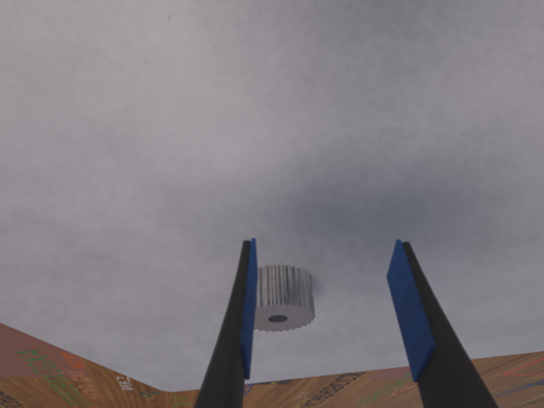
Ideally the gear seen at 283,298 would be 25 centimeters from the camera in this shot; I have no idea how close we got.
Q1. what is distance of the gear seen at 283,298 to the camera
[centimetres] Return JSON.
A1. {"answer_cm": 18.8}

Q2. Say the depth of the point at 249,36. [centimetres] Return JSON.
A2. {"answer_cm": 10.1}

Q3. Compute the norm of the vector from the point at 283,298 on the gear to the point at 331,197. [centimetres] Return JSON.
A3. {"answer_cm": 6.3}

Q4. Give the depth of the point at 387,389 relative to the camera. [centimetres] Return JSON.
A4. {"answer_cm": 47.5}

